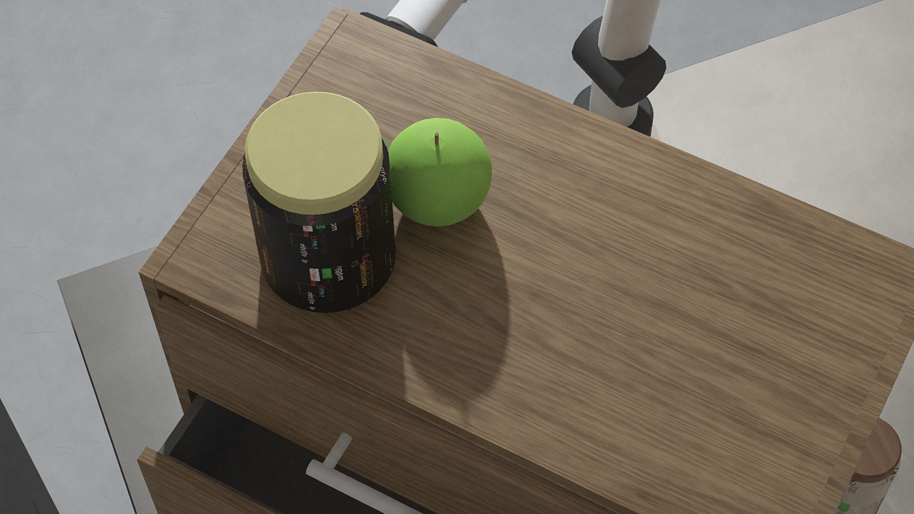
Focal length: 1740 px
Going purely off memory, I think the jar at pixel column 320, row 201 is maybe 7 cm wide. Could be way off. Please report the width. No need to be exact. 8 cm
